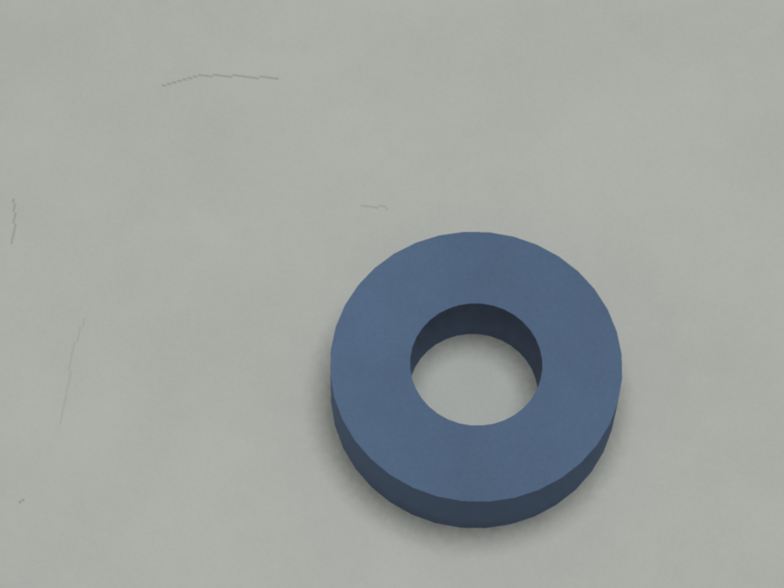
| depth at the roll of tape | 67.8 cm |
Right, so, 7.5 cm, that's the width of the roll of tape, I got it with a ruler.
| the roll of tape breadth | 7.5 cm |
